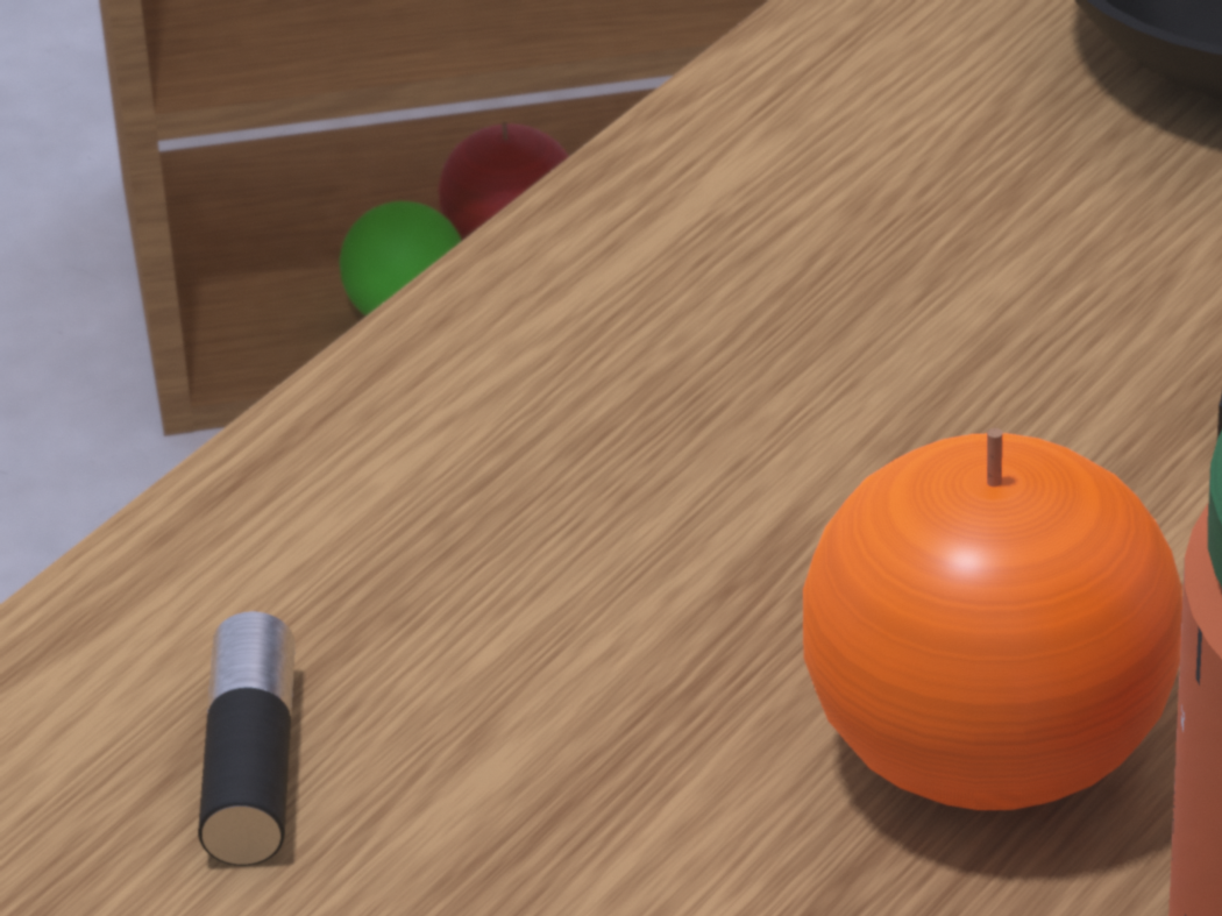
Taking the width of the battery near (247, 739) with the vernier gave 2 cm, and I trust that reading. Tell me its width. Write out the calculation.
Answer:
Actual span ≈ 2.0 cm (as stated)
So the width is 2.0 cm.
